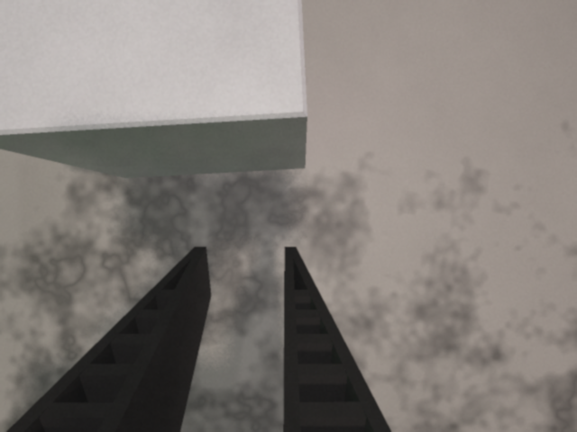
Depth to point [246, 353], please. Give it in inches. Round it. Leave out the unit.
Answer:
6
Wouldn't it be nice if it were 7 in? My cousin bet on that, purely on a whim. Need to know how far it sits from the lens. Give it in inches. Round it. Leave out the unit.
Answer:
6
